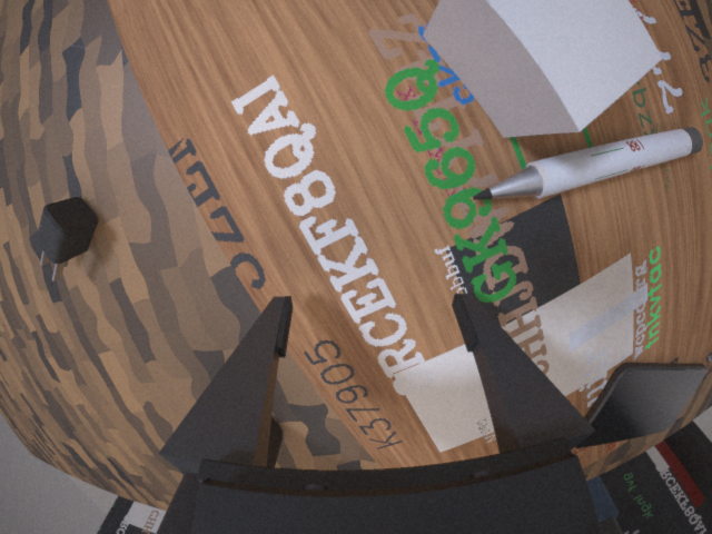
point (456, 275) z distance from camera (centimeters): 12.3
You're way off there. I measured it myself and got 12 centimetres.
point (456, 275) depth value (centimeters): 12
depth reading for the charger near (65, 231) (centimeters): 9.4
